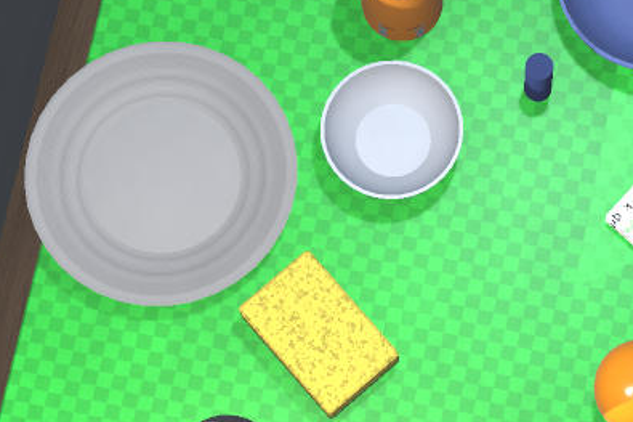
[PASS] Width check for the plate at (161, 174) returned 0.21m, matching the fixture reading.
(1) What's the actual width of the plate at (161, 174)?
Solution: 0.21m.
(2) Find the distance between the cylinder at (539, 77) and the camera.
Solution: 2.17m.
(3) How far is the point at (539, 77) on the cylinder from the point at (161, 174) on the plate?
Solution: 0.31m.
